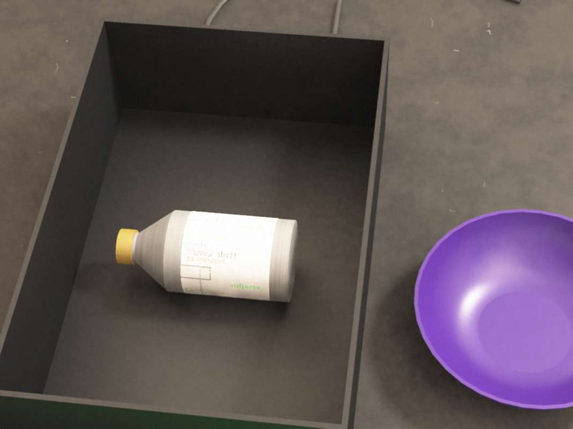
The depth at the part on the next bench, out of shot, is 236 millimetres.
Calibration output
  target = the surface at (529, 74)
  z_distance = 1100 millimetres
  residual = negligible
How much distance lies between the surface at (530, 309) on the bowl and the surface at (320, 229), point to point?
187 millimetres
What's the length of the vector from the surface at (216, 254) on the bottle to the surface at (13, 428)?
201 millimetres
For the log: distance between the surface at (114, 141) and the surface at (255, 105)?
131 millimetres
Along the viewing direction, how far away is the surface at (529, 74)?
1100 millimetres
